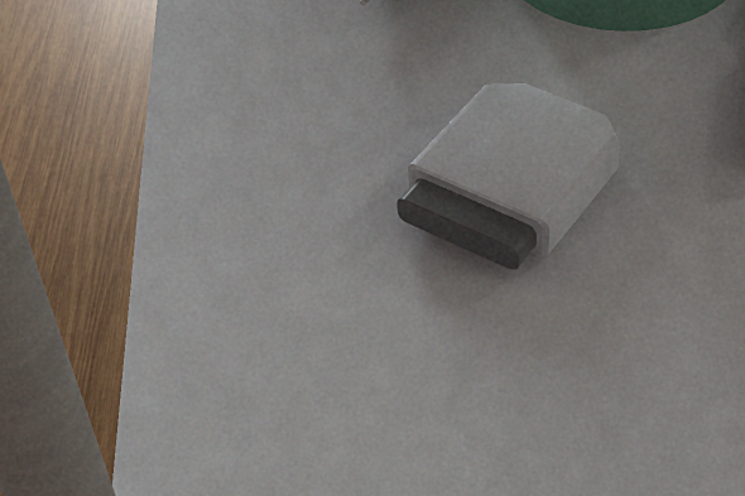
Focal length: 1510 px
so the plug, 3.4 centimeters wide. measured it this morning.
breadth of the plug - 3.4 centimeters
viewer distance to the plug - 30.1 centimeters
